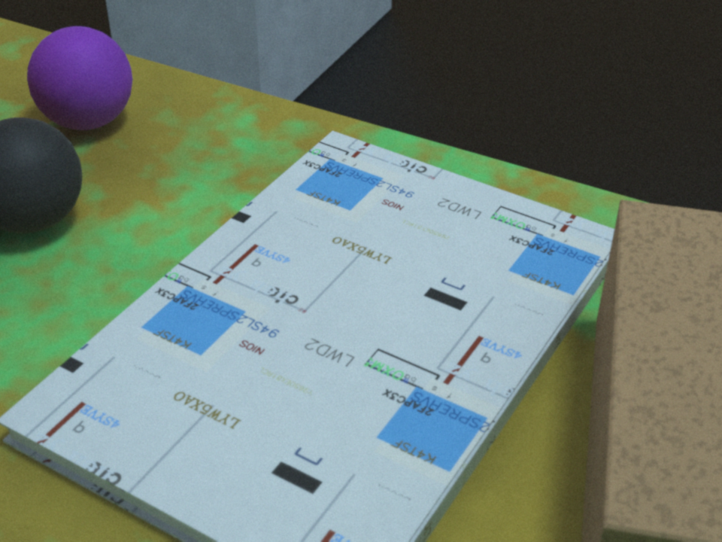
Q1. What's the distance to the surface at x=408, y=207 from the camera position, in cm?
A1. About 41.5 cm

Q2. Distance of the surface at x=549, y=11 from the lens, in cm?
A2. About 195.5 cm

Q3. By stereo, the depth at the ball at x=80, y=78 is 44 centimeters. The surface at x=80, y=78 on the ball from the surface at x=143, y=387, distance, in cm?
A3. About 15.6 cm

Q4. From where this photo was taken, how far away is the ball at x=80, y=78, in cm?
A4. 44 cm

